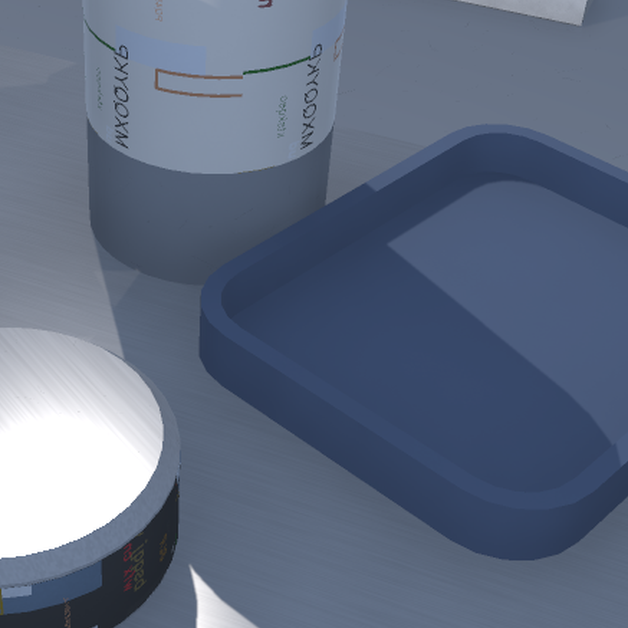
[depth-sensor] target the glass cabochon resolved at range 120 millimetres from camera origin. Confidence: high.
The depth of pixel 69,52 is 2025 millimetres.
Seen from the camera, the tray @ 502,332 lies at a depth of 404 millimetres.
